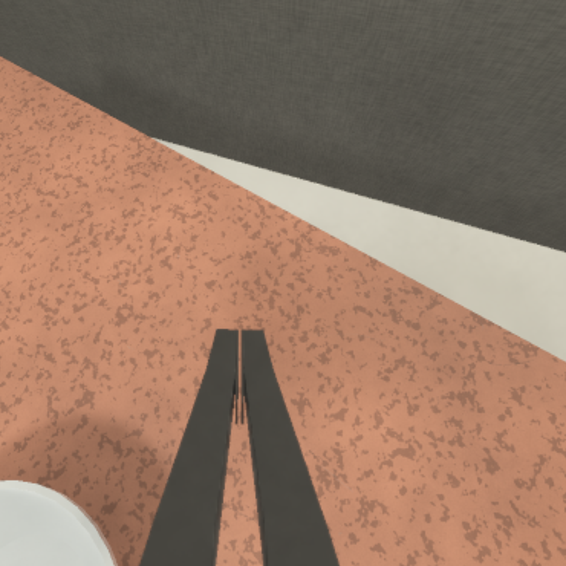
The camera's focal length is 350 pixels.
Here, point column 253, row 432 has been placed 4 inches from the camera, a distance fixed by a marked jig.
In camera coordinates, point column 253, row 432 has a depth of 4 inches.
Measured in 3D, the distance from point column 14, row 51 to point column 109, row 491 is 28 inches.
